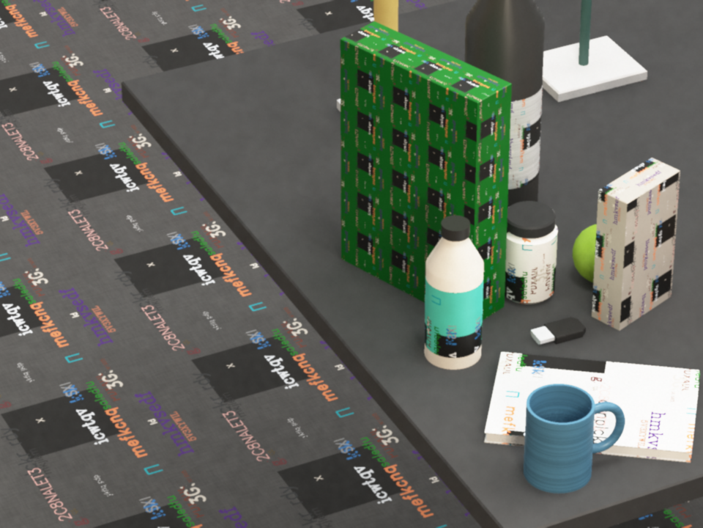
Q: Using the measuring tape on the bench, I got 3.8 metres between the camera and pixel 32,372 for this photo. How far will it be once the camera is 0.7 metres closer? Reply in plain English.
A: It works out to 3.1 metres.
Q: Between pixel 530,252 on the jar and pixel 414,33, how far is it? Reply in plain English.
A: 0.55 metres
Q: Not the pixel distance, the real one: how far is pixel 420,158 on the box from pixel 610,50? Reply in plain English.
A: Straight line: 0.53 metres.
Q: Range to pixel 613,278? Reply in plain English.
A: The camera is 2.74 metres from pixel 613,278.
